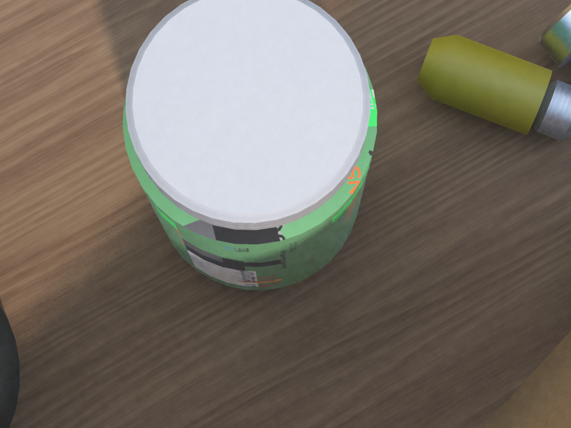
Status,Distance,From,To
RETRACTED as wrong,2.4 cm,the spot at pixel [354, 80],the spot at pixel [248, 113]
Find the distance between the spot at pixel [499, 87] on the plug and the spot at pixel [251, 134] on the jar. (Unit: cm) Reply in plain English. Straight-line distance, the spot at pixel [499, 87] on the plug to the spot at pixel [251, 134] on the jar: 13.5 cm.
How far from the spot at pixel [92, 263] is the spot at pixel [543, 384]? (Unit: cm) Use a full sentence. From the spot at pixel [543, 384] to the spot at pixel [92, 263] it is 15.7 cm.
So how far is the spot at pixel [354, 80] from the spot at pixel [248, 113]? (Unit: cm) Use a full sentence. The segment joining the spot at pixel [354, 80] and the spot at pixel [248, 113] has a length of 2.8 cm.
